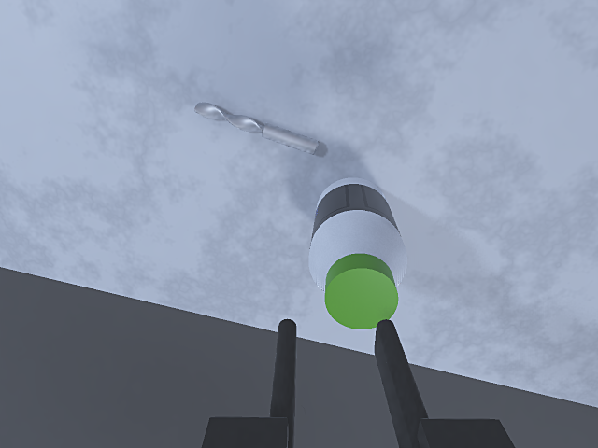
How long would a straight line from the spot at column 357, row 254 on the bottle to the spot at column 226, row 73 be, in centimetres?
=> approximately 14 centimeters
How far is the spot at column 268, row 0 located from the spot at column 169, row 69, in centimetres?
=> approximately 7.2 centimeters
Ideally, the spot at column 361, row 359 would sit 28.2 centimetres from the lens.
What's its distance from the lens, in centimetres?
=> approximately 29 centimeters
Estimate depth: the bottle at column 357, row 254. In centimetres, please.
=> approximately 15.2 centimeters
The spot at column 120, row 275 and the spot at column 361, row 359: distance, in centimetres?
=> approximately 20.4 centimeters
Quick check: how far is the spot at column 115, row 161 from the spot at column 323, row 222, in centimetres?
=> approximately 15.9 centimeters
